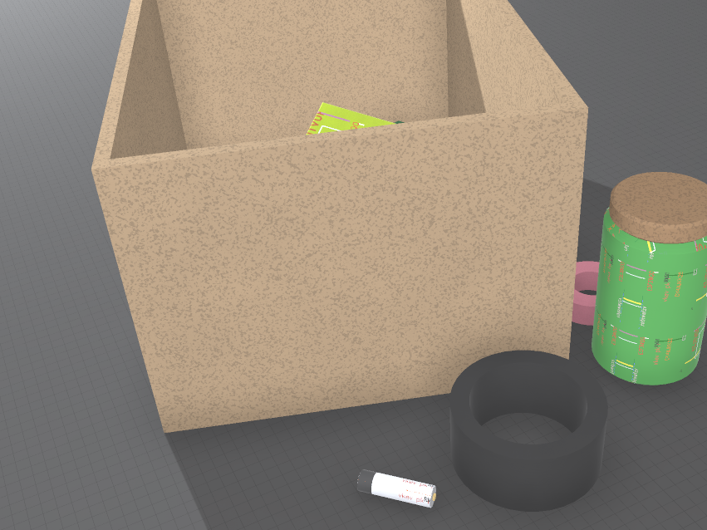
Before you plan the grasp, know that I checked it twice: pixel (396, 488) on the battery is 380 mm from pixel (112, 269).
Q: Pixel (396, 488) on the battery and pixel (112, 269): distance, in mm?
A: 380 millimetres
